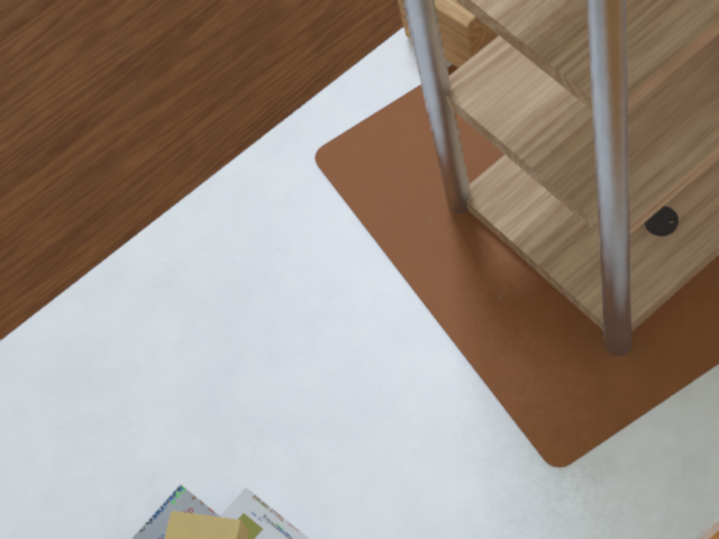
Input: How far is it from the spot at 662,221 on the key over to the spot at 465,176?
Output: Just about 6.2 inches.
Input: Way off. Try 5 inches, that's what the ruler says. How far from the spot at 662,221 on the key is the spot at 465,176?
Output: It's 5 inches.
